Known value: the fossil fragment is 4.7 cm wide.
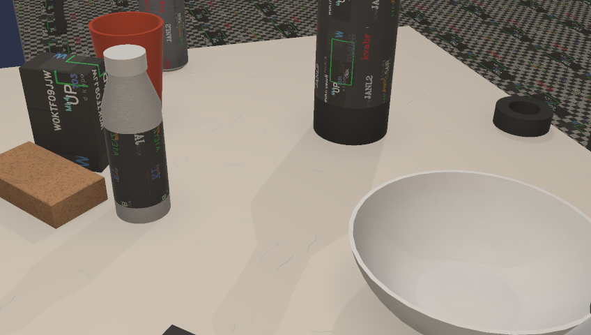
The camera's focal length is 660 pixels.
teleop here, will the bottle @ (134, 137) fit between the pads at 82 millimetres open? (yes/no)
Yes.
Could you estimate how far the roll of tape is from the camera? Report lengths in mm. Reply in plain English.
Around 661 millimetres.
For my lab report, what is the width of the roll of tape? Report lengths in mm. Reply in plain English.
That'd be about 55 millimetres.
